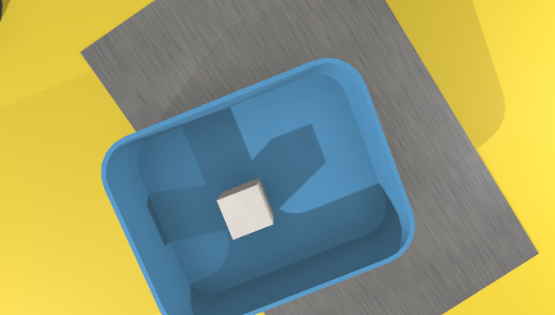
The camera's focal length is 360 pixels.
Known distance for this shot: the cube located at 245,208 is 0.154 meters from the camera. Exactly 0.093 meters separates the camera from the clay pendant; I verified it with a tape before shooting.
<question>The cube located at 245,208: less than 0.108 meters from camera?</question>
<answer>No.</answer>
